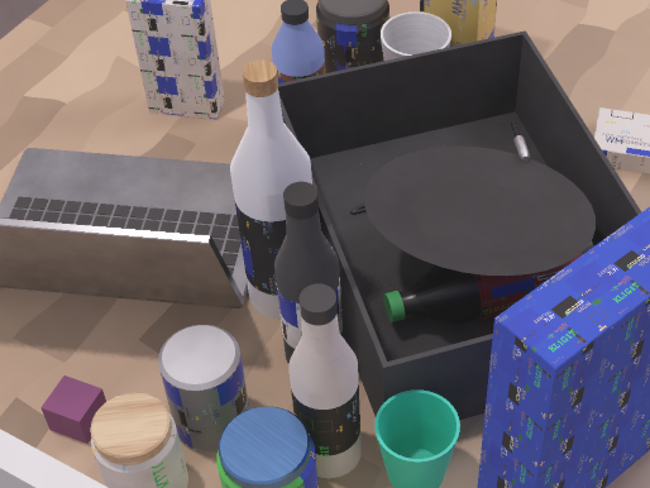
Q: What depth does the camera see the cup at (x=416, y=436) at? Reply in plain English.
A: I'd estimate 1106 millimeters.
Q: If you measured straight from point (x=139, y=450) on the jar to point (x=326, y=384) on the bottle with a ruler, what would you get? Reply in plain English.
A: Roughly 170 millimeters in a straight line.
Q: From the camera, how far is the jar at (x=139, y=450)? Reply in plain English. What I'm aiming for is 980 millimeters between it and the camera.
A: Estimated at 1012 millimeters.
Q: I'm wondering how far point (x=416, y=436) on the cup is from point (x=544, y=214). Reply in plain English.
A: My estimate is 267 millimeters.
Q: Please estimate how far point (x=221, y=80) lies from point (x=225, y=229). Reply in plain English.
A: It's about 230 millimeters.
